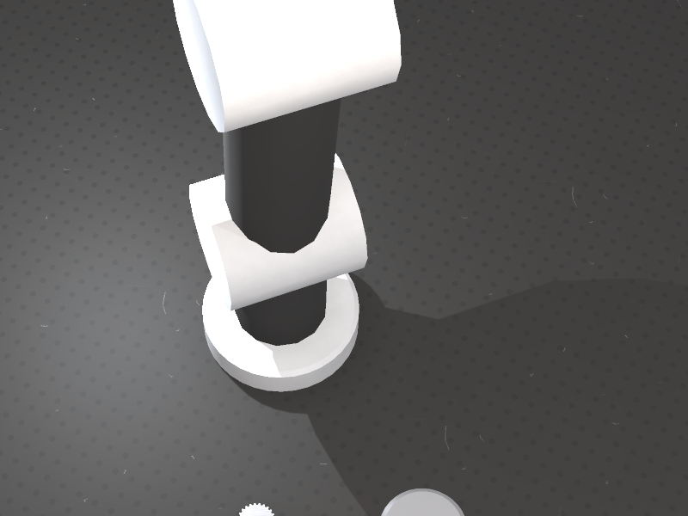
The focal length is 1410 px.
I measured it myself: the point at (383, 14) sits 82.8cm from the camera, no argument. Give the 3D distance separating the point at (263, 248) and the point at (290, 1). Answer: 28.7cm
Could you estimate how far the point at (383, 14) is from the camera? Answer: 82.8cm
